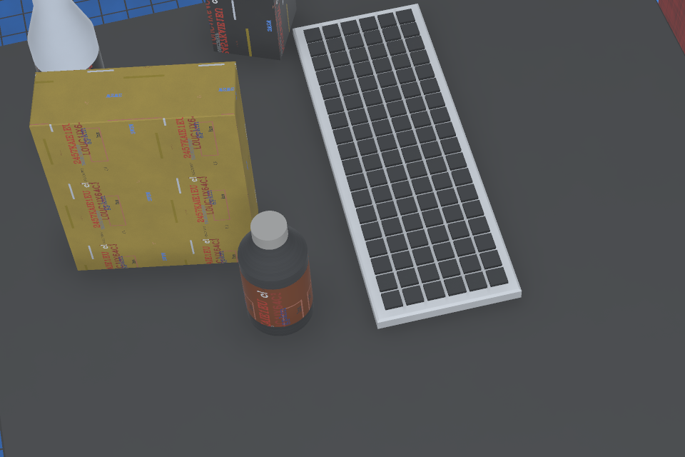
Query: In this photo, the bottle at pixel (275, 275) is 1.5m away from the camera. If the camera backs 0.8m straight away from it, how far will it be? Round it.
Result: It works out to 2.3m.
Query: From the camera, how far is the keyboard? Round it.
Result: 1.7m from the camera.
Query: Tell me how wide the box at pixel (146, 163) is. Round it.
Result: 0.2m wide.
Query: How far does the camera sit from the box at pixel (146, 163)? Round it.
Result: The camera is 1.5m from the box at pixel (146, 163).
